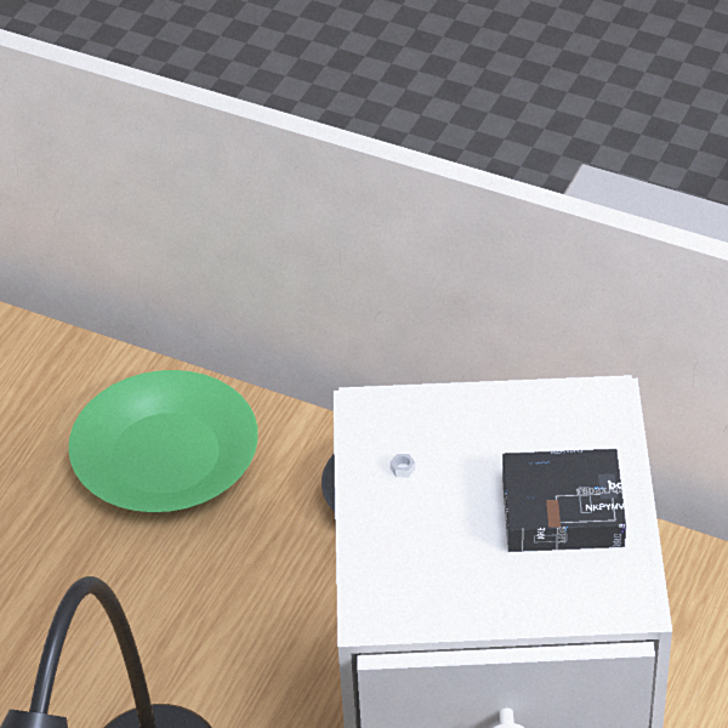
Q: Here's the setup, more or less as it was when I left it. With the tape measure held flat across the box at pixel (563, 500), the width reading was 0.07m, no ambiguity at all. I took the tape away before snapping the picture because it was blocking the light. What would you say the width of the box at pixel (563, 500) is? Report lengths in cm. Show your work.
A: Actual span = 7.0 cm (as stated)
So the width is 7.0 cm.
